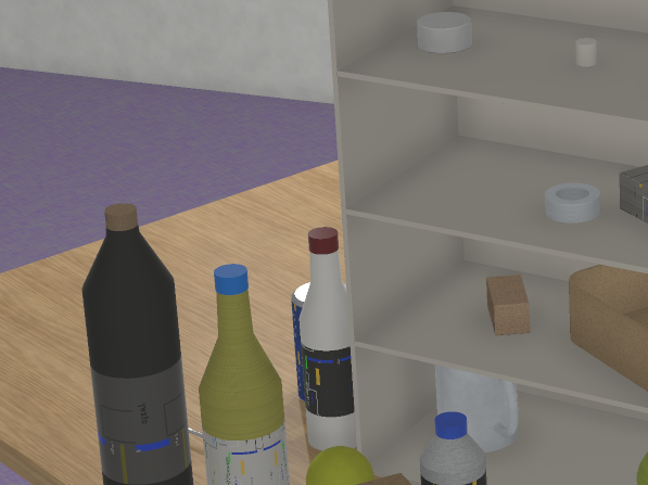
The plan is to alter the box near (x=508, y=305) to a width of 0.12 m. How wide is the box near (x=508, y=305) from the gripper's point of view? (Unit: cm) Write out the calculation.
Depth ≈ 230.1 cm
Opposite edges: (487, 306), (527, 303)
Apparent size = sqrt((527 - 487)^2 + (306 - 303)^2) = 40 px
Focal length ≈ 2360 px
Actual size = depth * apparent size / focal length = 230.1 * 40 / 2360 = 3.9 cm
